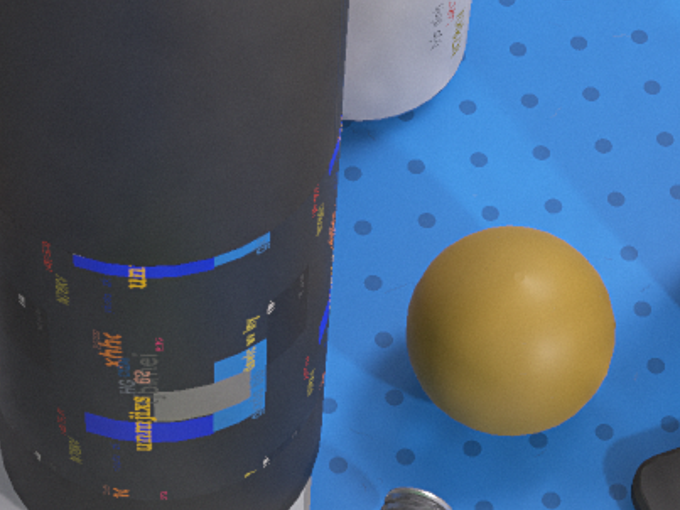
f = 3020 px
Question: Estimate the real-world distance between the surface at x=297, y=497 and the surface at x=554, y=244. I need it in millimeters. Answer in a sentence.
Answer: Measured point to point, the surface at x=297, y=497 and the surface at x=554, y=244 are 97 mm apart.

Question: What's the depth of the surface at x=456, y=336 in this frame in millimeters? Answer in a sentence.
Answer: Measured from the camera, the surface at x=456, y=336 is 793 mm away.

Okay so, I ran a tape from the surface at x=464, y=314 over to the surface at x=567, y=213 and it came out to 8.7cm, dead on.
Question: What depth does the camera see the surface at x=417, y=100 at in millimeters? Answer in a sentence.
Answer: The range from the camera to the surface at x=417, y=100 is 853 mm.

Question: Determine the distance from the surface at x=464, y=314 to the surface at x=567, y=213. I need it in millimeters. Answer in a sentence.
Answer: The Euclidean distance from the surface at x=464, y=314 to the surface at x=567, y=213 measures 87 mm.

